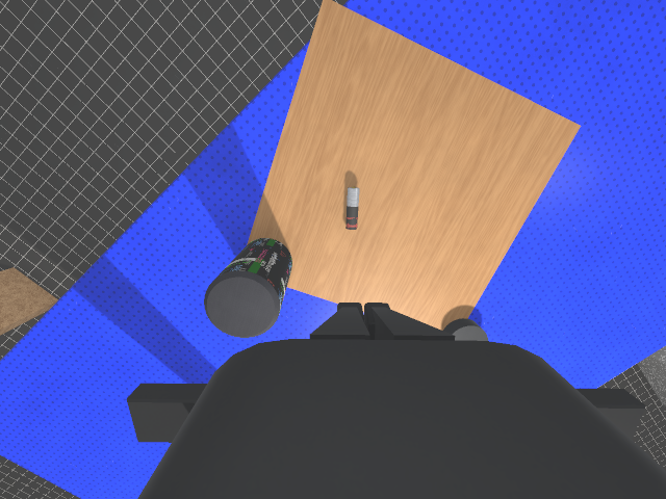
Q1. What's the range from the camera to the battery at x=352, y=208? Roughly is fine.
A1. 0.32 meters

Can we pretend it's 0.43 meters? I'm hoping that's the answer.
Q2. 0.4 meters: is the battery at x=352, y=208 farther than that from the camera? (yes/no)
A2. No

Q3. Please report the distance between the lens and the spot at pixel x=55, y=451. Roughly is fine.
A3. 0.42 meters

